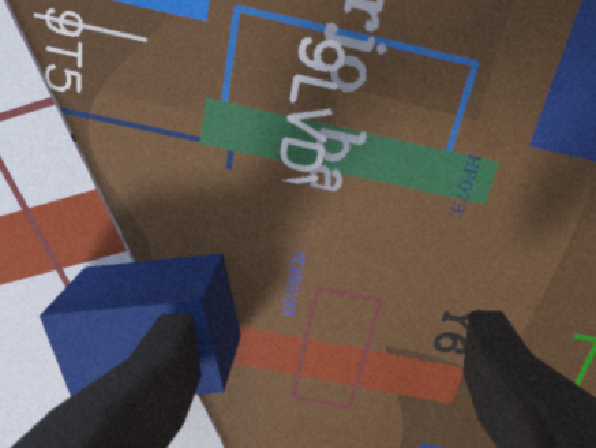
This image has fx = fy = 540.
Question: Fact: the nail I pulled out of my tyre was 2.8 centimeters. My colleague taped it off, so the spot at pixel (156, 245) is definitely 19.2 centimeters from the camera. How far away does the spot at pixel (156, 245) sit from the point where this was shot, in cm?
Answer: The camera is 19.2 centimetres from the spot at pixel (156, 245).

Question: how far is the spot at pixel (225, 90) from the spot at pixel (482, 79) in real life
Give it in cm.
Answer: Straight line: 7.8 centimetres.

